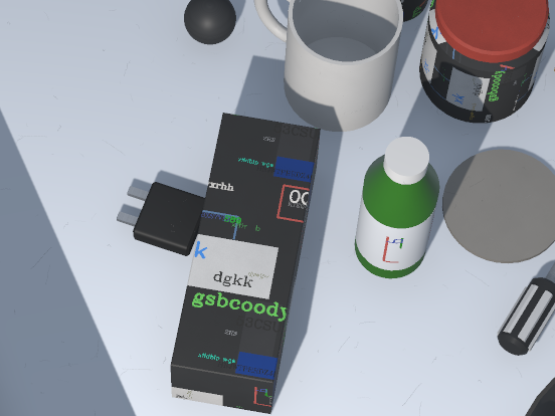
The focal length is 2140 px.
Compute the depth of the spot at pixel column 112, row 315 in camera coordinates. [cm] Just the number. 155
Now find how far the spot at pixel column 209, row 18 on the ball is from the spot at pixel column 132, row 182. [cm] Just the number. 14
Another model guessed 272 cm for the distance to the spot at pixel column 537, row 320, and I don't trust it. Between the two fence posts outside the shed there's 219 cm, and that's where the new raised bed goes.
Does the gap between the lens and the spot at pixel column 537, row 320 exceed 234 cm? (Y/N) N
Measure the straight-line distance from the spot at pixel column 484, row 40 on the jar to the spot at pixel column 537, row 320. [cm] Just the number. 20
